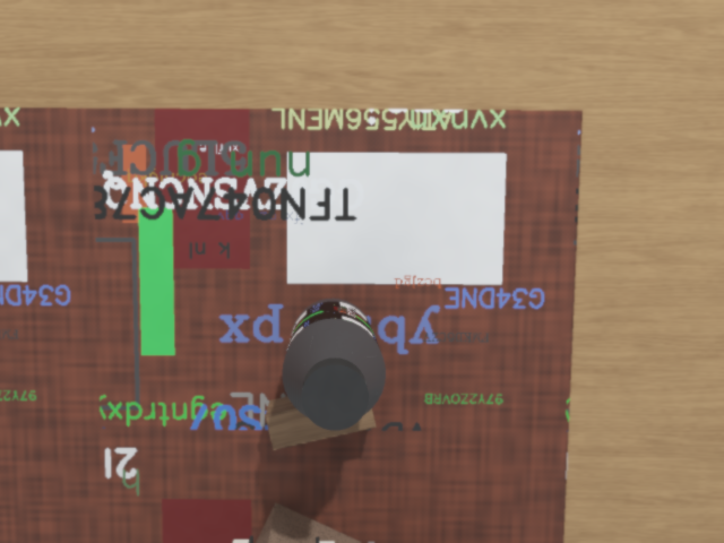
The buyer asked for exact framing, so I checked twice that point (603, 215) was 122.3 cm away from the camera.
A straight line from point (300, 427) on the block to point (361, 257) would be 12.2 cm long.
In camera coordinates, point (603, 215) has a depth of 122.3 cm.
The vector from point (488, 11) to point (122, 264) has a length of 99.1 cm.
